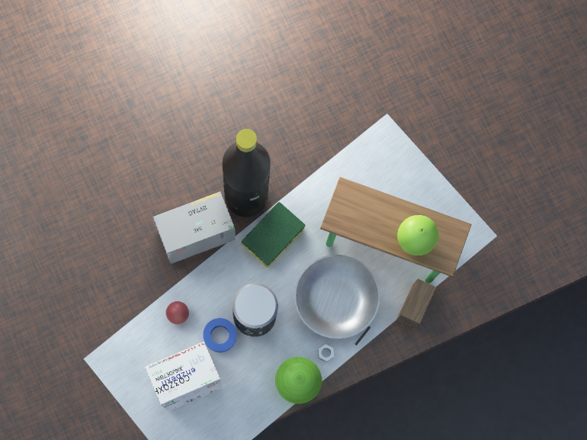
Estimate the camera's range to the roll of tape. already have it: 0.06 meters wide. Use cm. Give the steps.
Actual size ≈ 6.0 cm (as stated)
Opposite edges: (203, 335), (235, 335)
Size in the image = 235 − 203 = 32 px
Focal length ≈ 980 px
Distance = focal length × actual size / size in the image = 980 × 6.0 / 32 = 183.8 cm
